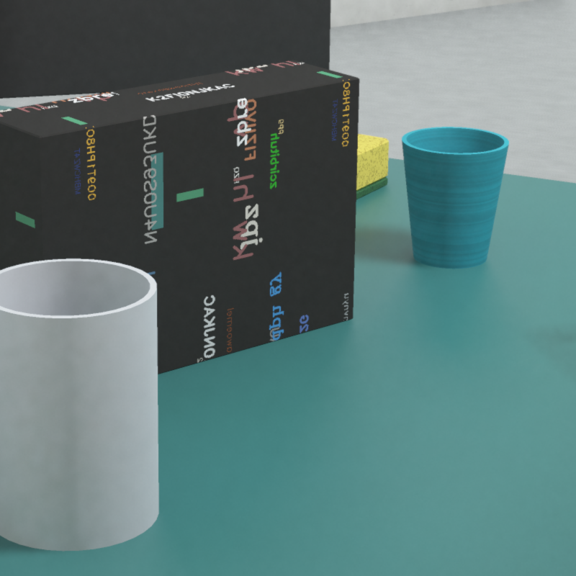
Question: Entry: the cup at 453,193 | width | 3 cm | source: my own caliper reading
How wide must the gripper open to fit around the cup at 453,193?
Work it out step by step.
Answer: Actual size = 3.0 cm (from the question)
There's nothing to calculate: the width is 3.0 cm.
